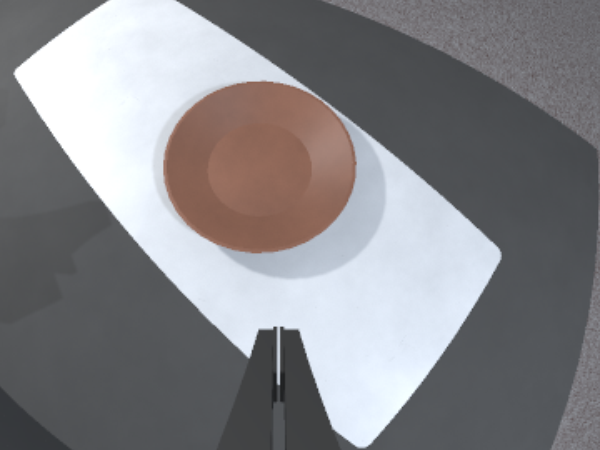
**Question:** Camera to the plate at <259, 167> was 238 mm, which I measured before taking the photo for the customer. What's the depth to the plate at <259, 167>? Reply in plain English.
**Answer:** The depth of the plate at <259, 167> is 238 mm.

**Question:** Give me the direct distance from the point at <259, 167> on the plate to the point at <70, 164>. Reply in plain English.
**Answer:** The distance from the point at <259, 167> on the plate to the point at <70, 164> is 148 mm.

